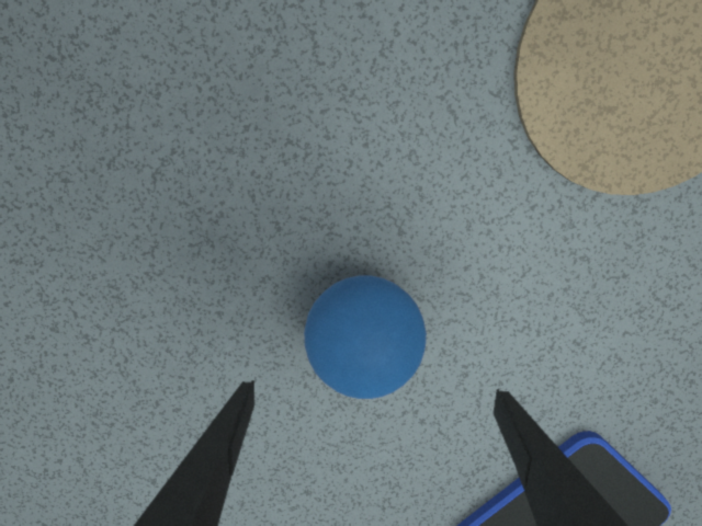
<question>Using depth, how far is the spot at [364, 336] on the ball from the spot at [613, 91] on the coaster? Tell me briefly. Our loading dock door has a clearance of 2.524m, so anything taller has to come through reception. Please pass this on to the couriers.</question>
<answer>Somewhere around 0.131m.</answer>
